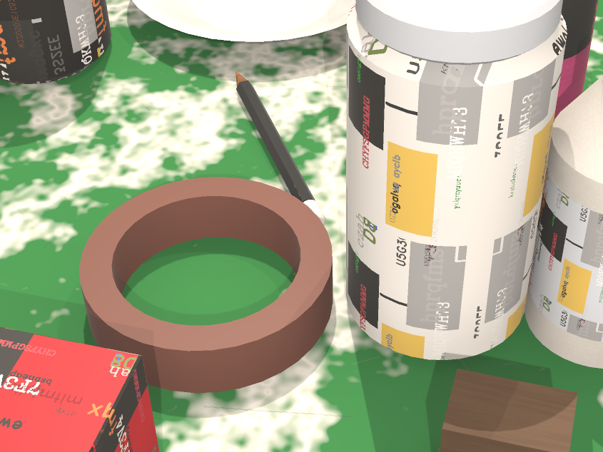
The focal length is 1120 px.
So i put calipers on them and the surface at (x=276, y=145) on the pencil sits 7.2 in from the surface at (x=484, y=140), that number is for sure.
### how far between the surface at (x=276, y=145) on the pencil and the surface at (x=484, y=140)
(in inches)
7.2 in

